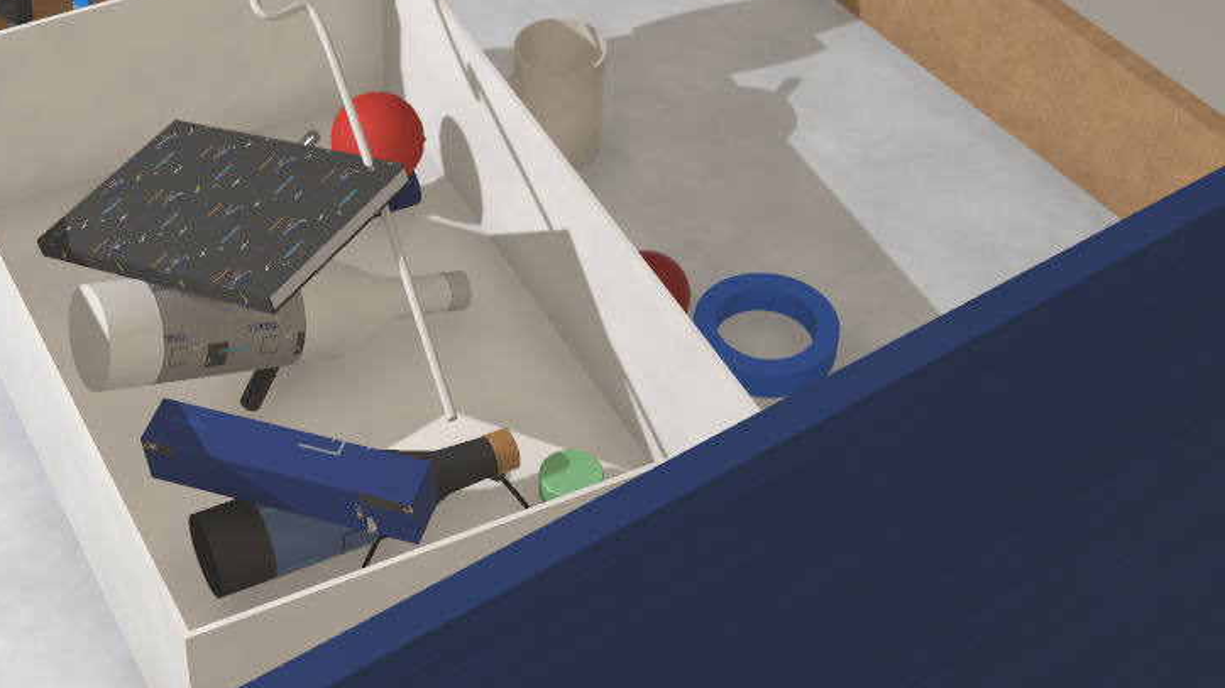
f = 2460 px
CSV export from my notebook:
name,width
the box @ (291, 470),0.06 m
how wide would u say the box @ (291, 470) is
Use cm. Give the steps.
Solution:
Real span ≈ 6.0 cm (your figure)
Answer: 6.0 cm
